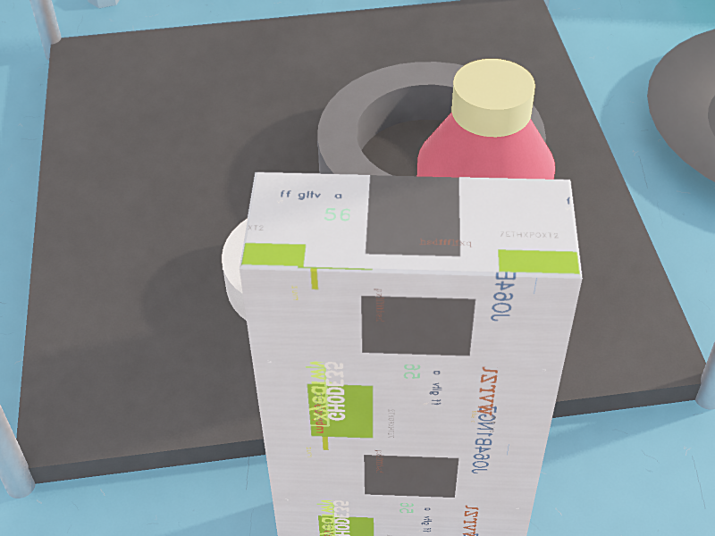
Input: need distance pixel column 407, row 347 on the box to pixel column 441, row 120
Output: 299 mm
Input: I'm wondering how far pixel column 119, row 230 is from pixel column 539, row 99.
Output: 241 mm
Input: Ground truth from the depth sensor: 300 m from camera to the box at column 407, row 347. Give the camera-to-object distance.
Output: About 304 mm, going by the photo. Is 300 m a typo?
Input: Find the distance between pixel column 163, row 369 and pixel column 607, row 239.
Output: 222 mm
